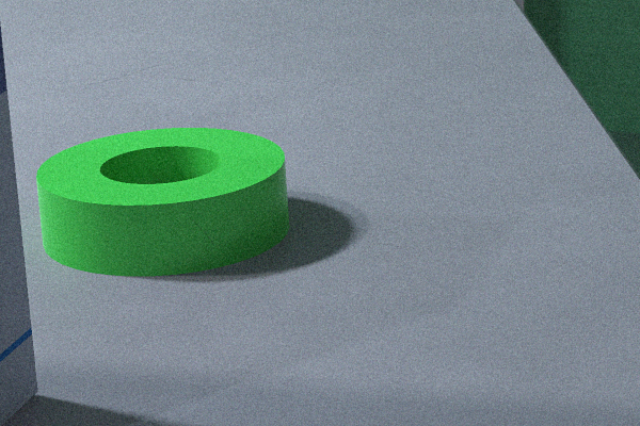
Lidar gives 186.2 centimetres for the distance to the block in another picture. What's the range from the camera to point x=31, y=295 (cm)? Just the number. 65
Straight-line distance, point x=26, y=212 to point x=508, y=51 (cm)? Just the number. 19.4
